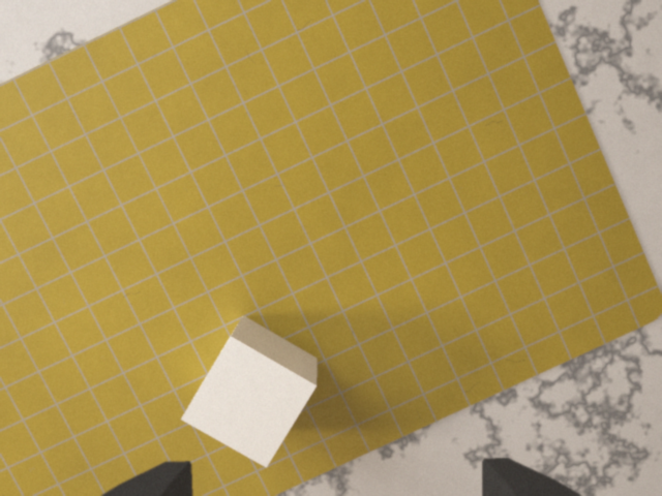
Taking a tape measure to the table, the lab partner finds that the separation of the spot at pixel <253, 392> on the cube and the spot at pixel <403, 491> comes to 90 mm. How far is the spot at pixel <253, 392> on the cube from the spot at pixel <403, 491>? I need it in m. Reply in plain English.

Straight line: 0.09 m.

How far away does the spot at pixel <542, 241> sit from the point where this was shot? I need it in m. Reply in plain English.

0.256 m.

